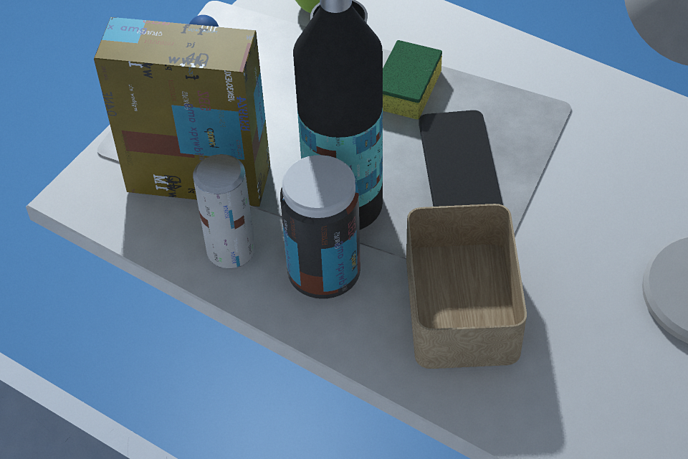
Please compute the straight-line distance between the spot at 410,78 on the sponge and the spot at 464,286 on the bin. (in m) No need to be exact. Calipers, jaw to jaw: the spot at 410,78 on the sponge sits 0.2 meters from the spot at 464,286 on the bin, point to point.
0.2 meters
